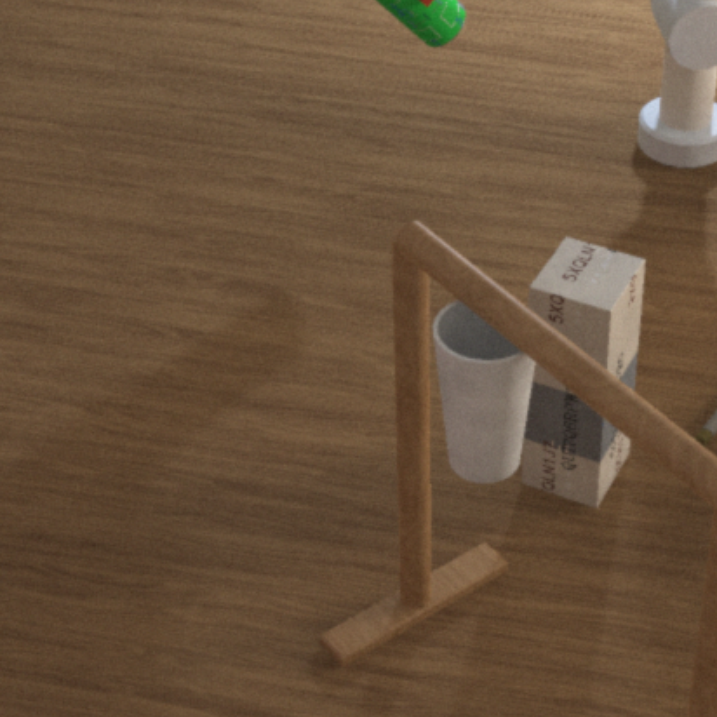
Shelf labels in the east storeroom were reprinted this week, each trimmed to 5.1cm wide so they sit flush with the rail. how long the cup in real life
about 10.8cm
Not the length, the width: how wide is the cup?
about 5.8cm
